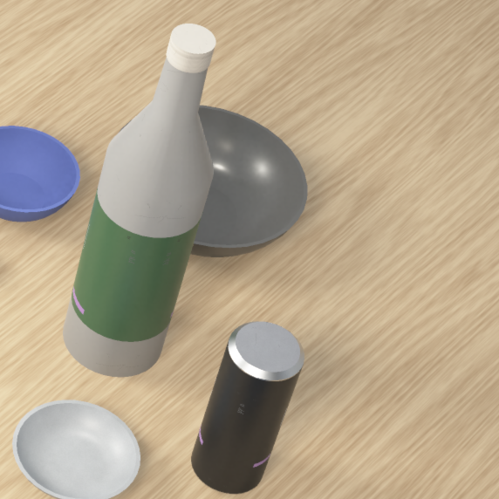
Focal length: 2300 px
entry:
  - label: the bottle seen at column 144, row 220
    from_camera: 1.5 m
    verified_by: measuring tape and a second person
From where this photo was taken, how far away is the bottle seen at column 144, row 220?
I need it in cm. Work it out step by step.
Distance from the camera ~ 150.0 cm (your figure)
No estimate is needed, so the answer is 150.0 cm.
